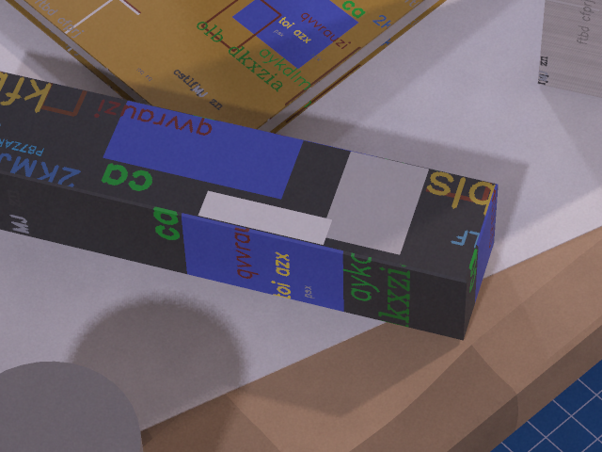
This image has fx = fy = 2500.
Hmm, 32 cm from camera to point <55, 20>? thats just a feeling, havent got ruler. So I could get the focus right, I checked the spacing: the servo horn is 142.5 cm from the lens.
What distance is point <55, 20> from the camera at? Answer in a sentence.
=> It's 94.5 cm away.
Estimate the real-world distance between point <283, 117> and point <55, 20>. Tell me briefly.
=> About 9.6 cm, straight-line.
